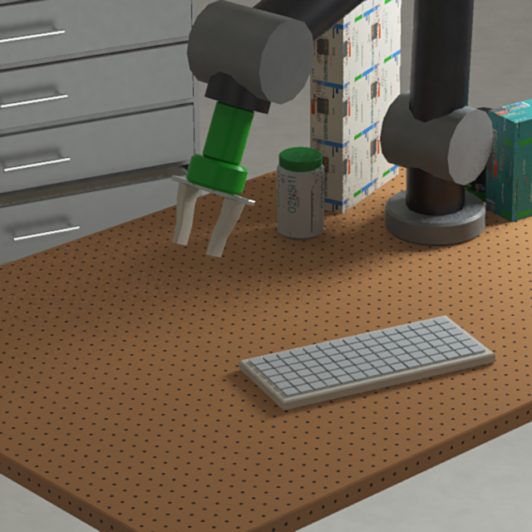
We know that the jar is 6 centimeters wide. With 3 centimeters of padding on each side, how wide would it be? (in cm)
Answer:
12 centimeters.
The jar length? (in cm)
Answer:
Approximately 12 centimeters.
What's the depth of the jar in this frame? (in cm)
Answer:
Approximately 344 centimeters.
